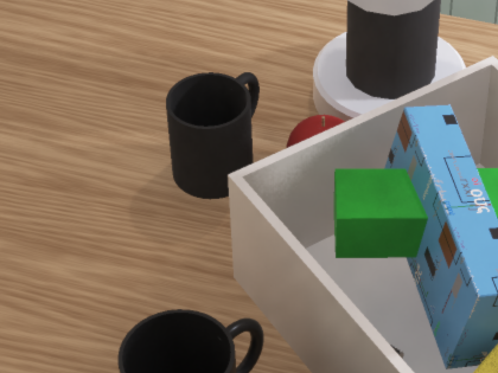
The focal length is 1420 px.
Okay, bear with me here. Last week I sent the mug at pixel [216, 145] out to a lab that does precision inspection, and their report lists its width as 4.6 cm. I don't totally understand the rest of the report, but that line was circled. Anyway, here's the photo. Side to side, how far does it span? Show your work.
Actual size: about 4.6 cm (your figure)
So the width is 4.6 cm.
